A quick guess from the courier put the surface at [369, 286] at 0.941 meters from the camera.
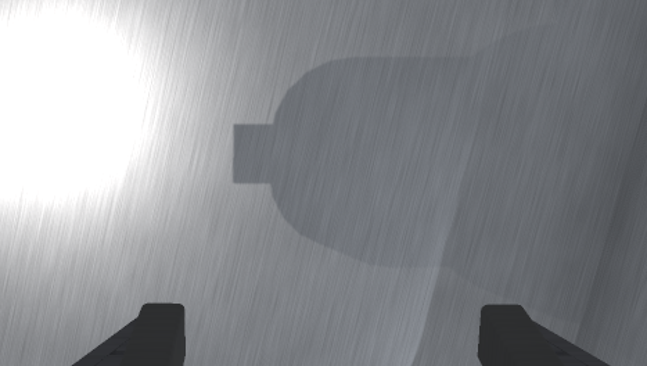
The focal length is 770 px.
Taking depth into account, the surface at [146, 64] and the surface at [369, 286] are 0.118 meters apart.
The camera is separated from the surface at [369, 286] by 0.3 meters.
